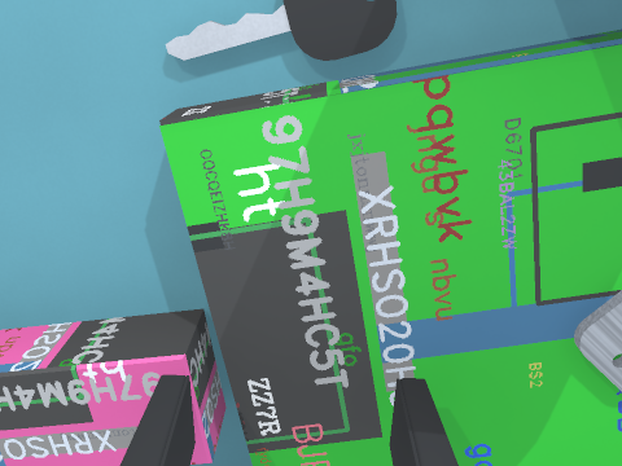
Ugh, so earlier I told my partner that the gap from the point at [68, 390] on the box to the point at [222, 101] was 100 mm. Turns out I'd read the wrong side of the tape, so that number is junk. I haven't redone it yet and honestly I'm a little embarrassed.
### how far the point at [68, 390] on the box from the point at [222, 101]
about 79 mm

